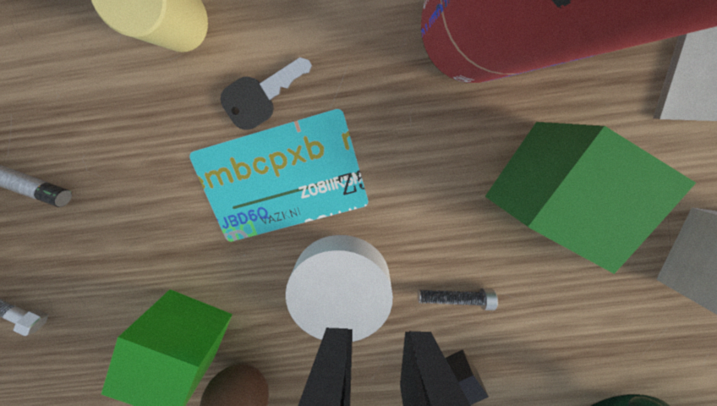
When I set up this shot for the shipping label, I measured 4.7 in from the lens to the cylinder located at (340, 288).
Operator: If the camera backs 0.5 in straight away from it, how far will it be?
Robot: 5.2 in.
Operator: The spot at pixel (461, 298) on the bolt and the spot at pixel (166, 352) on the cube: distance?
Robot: Approx. 4.7 in.
